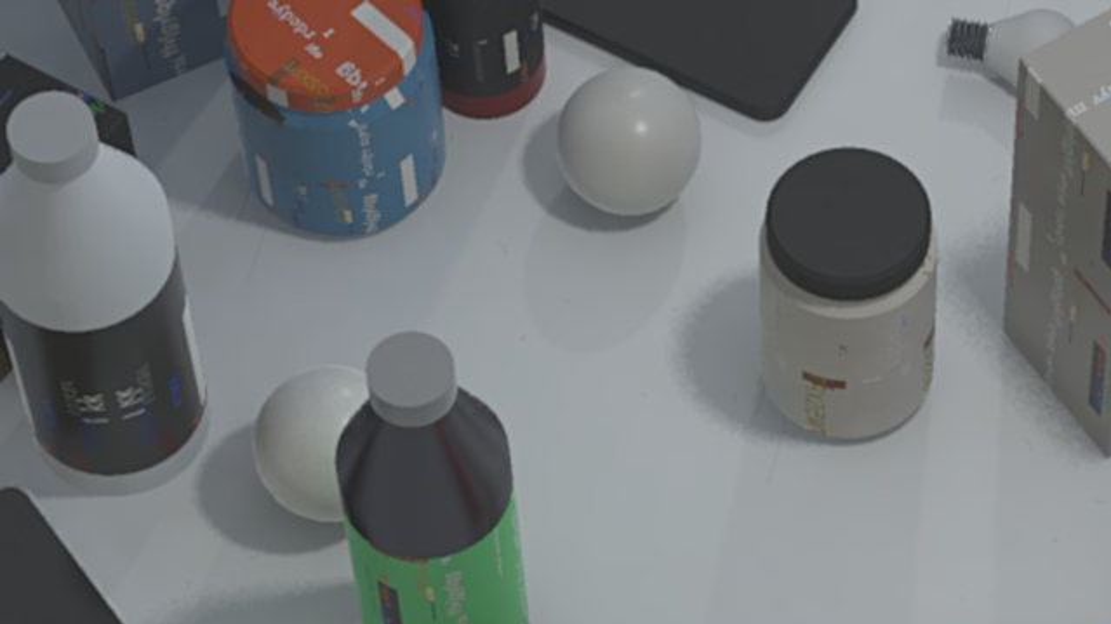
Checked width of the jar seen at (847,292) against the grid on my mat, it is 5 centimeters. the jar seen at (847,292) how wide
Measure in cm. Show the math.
Real size ≈ 5.0 cm (from the question)
No estimate is needed, so the answer is 5.0 cm.
